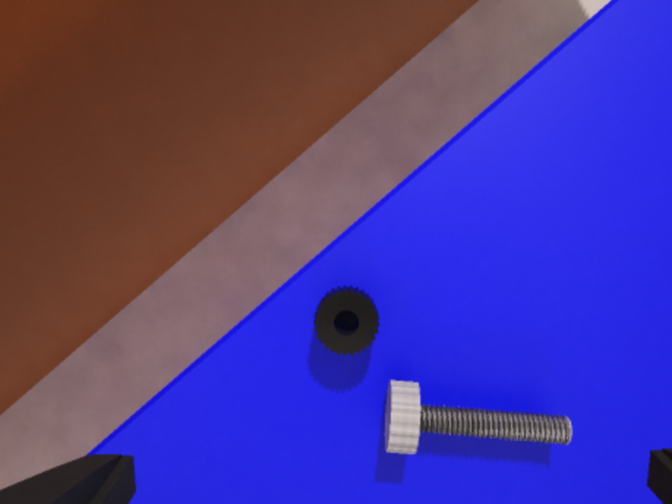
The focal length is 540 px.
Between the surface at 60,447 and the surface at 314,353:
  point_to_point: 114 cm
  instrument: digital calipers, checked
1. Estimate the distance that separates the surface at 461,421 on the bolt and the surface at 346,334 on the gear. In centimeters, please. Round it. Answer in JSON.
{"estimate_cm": 5}
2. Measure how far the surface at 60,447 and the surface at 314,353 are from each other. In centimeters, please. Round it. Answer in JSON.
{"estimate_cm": 114}
